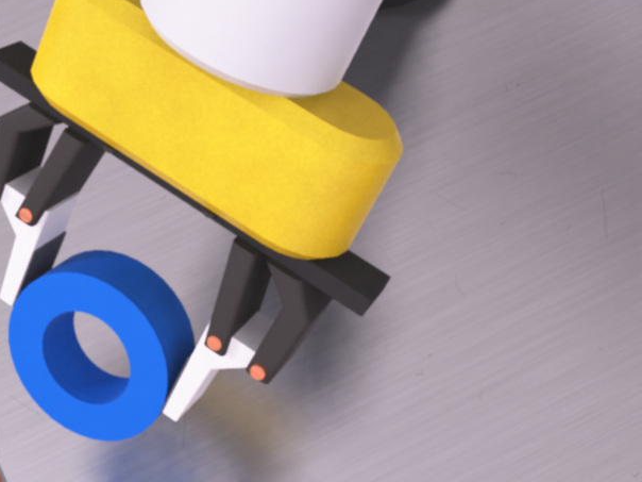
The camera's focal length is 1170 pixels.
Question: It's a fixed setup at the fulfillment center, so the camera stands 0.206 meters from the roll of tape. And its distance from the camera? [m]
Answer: 0.206 meters

